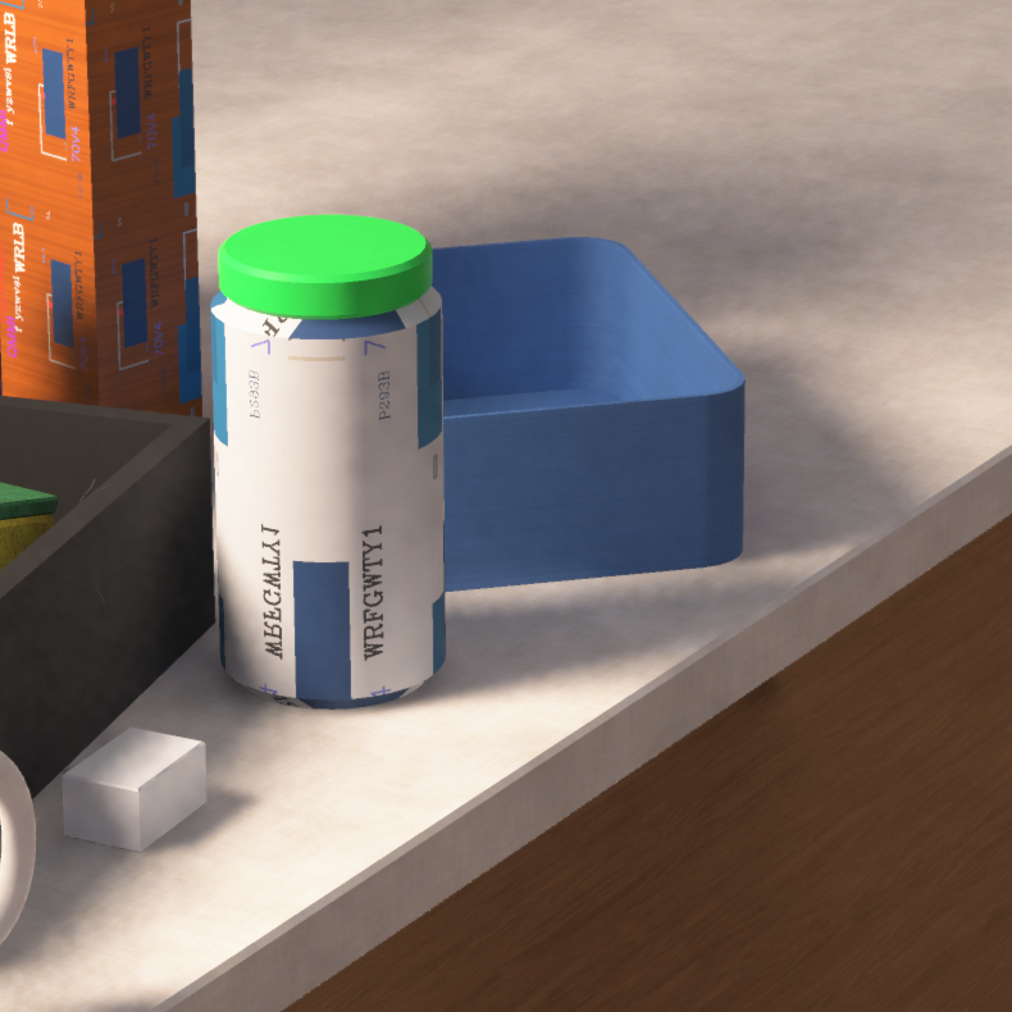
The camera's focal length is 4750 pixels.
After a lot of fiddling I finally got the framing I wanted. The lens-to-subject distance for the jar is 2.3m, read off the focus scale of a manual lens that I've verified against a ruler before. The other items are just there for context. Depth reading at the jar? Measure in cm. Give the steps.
Distance from the camera ≈ 230.0 cm (given)
Answer: 230.0 cm
